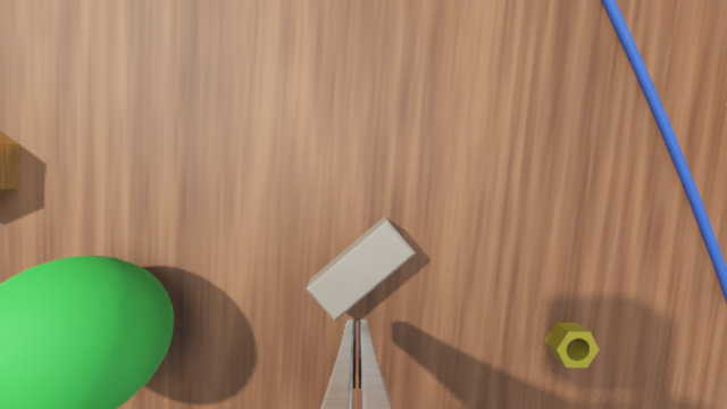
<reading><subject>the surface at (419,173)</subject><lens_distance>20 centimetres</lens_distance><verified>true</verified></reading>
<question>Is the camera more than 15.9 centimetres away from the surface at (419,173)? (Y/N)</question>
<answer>Y</answer>
